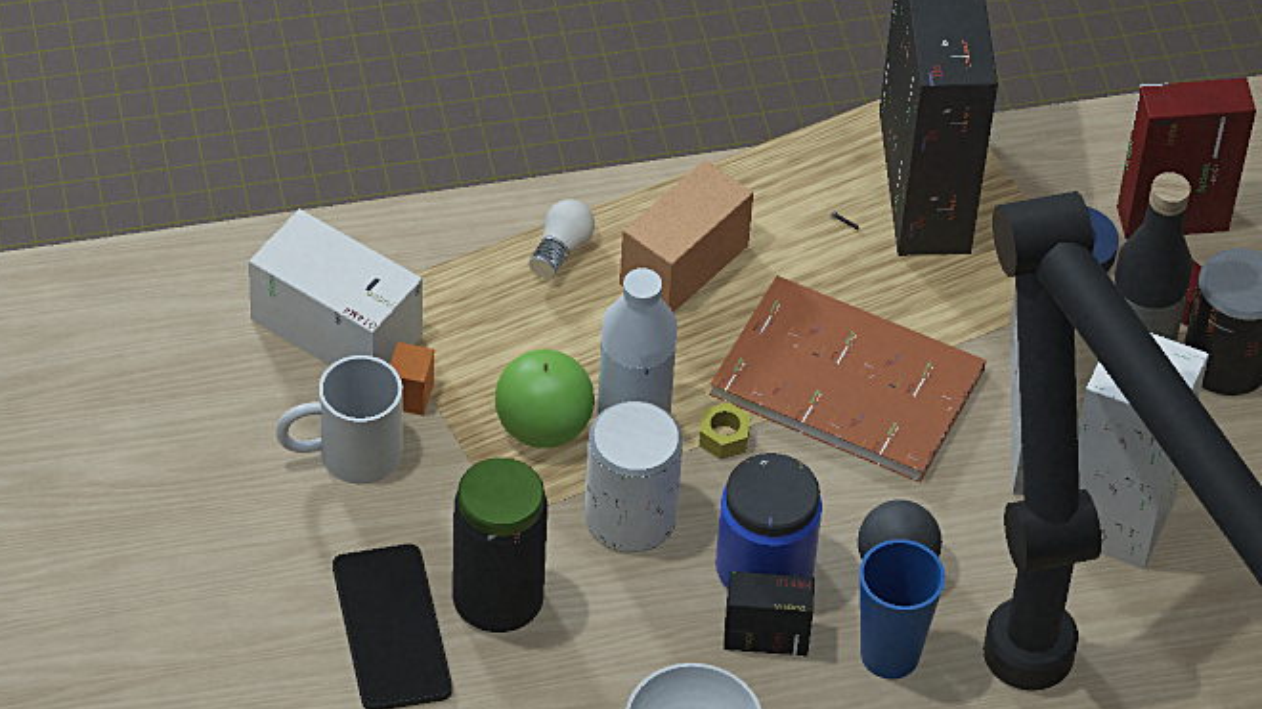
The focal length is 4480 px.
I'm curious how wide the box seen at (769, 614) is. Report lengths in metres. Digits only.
0.07
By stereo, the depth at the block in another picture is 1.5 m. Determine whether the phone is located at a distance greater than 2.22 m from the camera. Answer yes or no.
Yes
